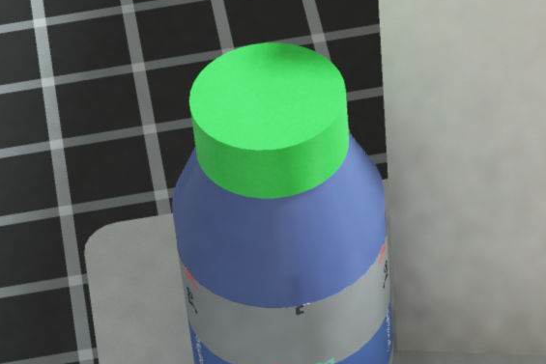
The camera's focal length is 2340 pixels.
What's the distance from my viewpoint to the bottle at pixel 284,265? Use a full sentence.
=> Seen from the camera, the bottle at pixel 284,265 lies at a depth of 454 mm.
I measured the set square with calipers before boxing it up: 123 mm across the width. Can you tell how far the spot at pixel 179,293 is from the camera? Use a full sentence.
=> The camera is separated from the spot at pixel 179,293 by 540 mm.
